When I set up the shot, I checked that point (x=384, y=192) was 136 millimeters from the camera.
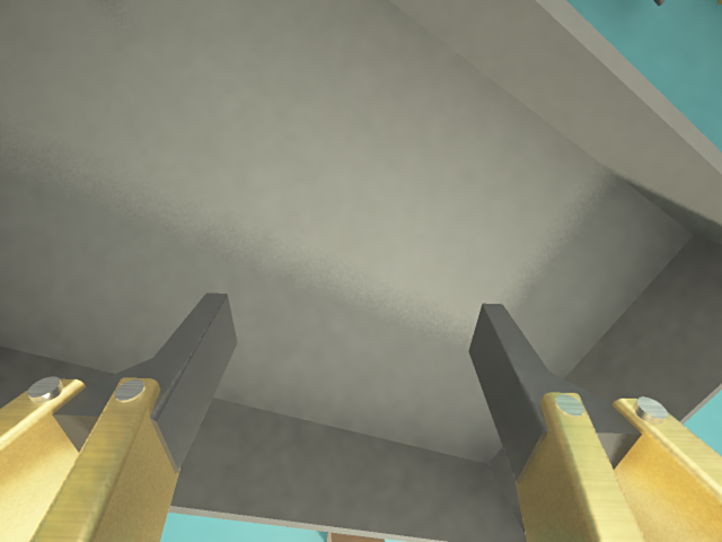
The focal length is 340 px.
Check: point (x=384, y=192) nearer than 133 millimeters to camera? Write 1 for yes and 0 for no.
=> 0
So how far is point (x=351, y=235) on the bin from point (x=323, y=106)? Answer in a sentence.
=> In the real scene, point (x=351, y=235) on the bin and point (x=323, y=106) are separated by 49 millimeters, point to point.
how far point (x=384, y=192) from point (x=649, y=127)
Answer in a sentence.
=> A straight line from point (x=384, y=192) to point (x=649, y=127) would be 83 millimeters long.
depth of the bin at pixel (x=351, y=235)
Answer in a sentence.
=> The z-distance from the camera to the bin at pixel (x=351, y=235) is 141 millimeters.
